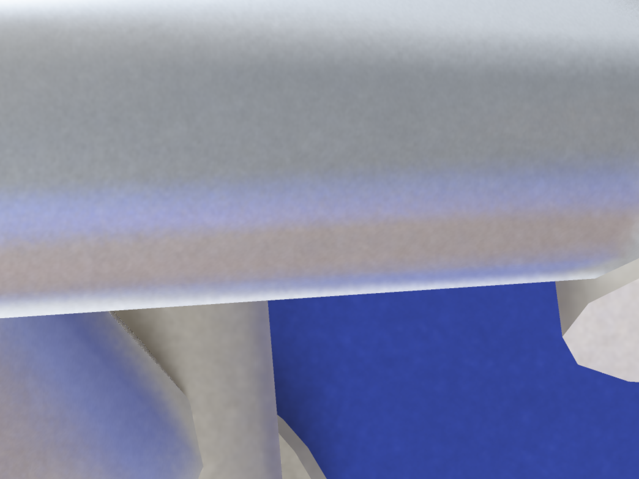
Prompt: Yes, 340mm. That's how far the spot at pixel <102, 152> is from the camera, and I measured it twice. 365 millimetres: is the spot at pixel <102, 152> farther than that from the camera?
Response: no

